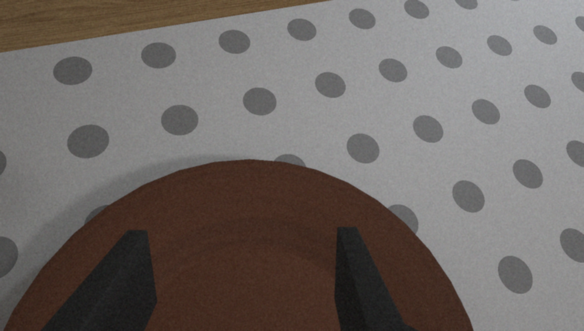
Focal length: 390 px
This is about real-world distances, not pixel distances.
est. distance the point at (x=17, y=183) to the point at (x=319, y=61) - 8.5 inches
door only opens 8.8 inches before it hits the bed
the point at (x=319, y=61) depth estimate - 11.8 inches
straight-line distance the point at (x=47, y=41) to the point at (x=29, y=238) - 45.1 inches
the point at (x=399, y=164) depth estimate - 10.7 inches
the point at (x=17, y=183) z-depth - 8.7 inches
